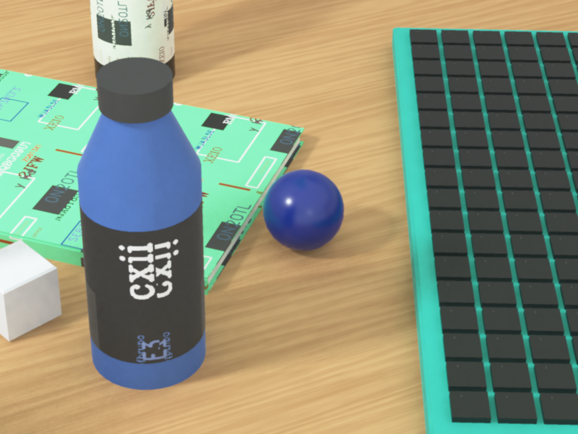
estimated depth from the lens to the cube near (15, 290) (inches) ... 25.7
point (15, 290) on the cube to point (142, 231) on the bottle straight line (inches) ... 3.6
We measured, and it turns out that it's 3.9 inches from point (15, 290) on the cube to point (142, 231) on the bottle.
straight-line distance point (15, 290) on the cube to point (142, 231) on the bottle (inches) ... 3.9
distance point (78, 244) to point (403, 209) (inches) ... 7.2
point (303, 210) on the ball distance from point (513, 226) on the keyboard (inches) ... 4.4
